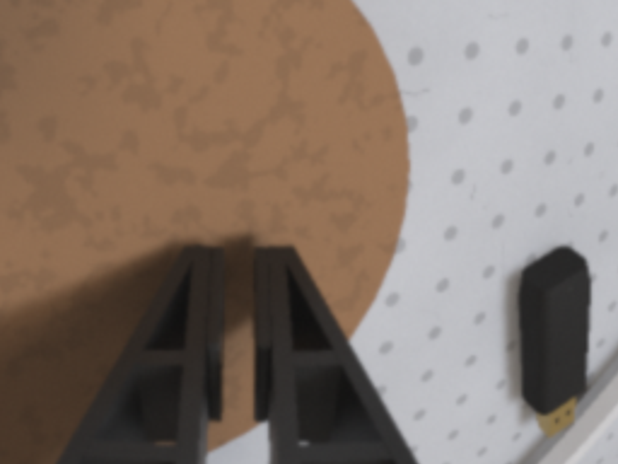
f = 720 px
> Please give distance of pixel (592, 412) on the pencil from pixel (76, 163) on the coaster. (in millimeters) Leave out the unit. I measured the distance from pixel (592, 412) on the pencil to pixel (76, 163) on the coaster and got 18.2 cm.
182
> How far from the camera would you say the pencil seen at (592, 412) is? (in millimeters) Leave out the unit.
216
